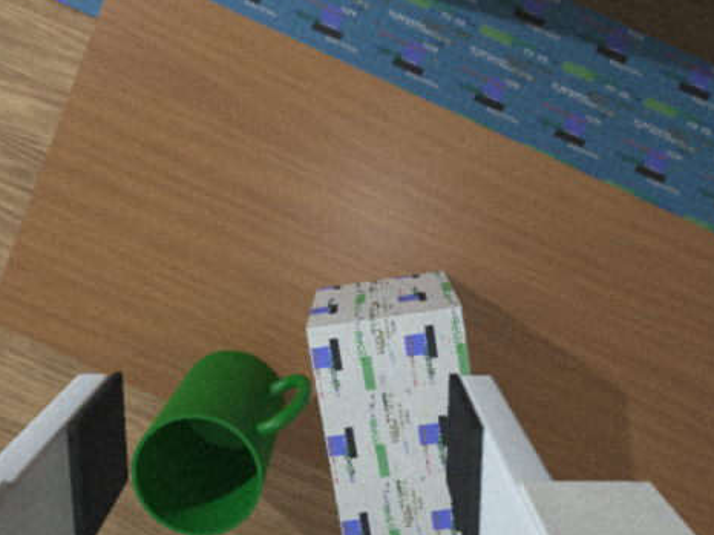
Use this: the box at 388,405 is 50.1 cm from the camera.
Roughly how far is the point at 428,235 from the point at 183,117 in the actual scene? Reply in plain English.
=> 25.4 cm
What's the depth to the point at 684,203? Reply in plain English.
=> It's 143.9 cm away.
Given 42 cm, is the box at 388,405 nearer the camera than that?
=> No
